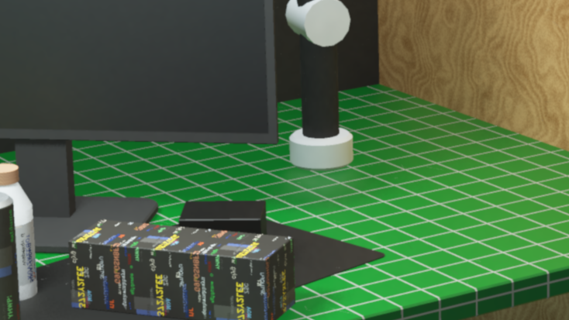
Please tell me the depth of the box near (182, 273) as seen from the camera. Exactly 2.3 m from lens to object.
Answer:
2.3 m
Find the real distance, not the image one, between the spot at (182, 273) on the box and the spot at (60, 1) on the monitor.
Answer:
0.4 m
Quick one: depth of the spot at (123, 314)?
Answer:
2.3 m
